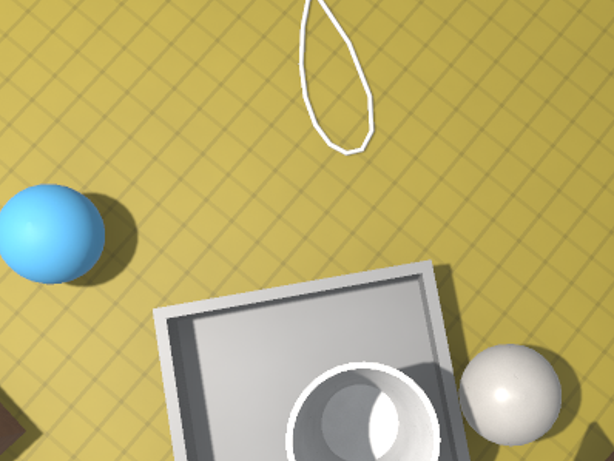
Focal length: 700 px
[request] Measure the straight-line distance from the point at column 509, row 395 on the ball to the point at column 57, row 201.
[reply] roughly 10.4 inches
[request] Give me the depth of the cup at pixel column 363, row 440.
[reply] About 15.8 inches from the camera.
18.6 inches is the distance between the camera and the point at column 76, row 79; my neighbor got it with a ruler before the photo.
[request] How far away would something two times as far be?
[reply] That would be 37.2 inches.
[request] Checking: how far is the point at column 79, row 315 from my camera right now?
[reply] The depth is 17.5 inches.
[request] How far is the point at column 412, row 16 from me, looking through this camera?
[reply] The camera is 18.4 inches from the point at column 412, row 16.
